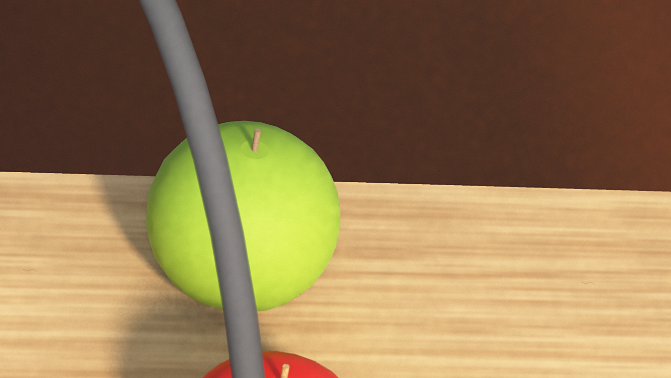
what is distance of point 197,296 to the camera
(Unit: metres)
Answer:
1.05 meters
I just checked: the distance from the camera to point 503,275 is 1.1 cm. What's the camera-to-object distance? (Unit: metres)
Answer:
Roughly 1.11 meters. The 1.1 cm figure must have the wrong number or unit.
